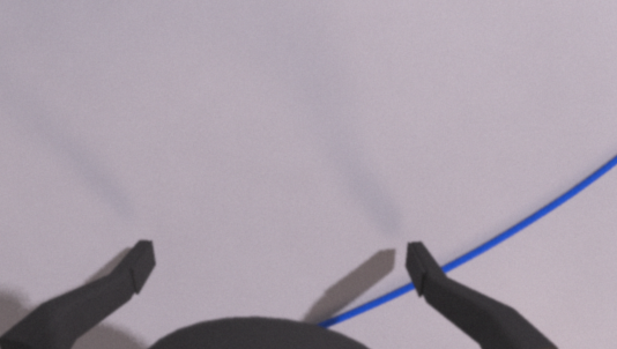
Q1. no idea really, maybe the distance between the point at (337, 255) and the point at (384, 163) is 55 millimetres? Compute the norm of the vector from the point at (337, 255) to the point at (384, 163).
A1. 41 millimetres.

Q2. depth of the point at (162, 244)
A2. 161 millimetres.

